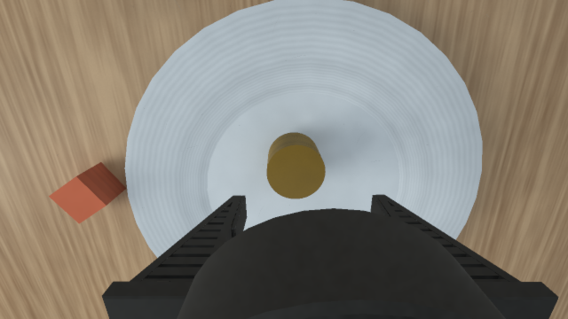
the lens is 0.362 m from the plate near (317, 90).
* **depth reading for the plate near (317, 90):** 0.362 m
